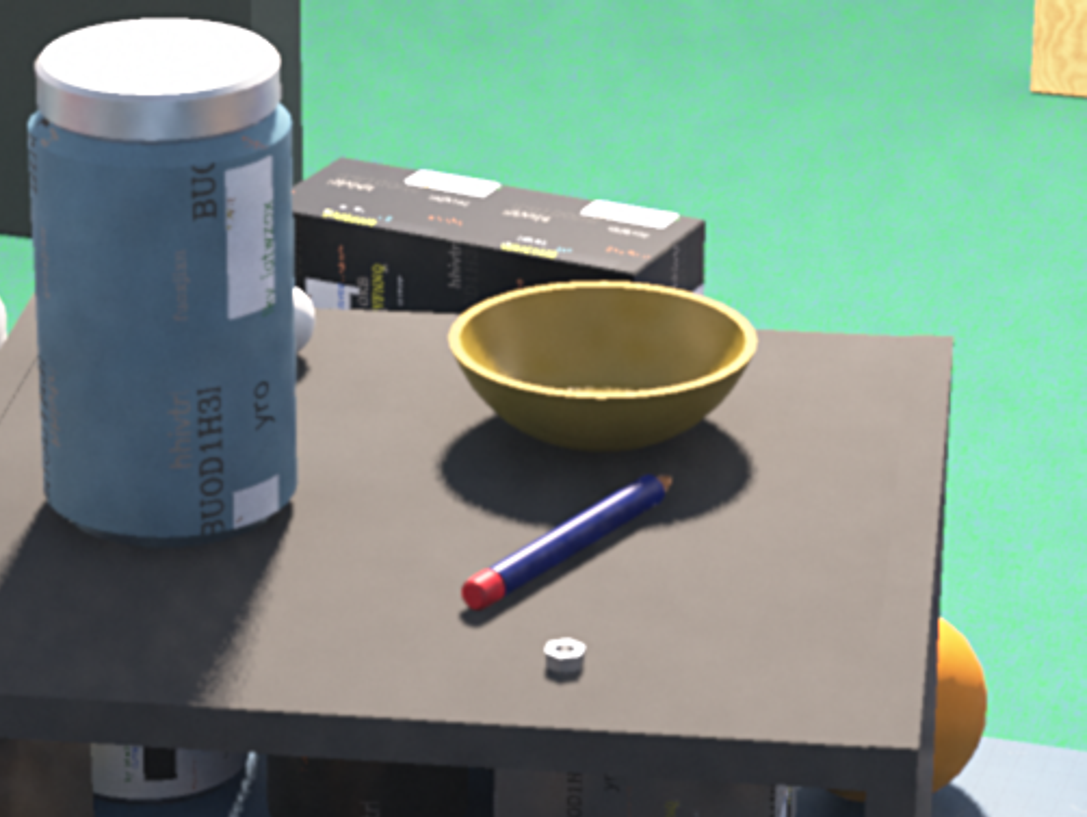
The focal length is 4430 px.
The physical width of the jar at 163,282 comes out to 0.07 m.
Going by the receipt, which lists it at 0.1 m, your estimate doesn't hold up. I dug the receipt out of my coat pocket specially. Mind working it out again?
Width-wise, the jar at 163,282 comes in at 0.1 m.
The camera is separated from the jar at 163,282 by 1.69 m.
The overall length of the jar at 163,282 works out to 0.21 m.
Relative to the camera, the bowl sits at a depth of 1.88 m.
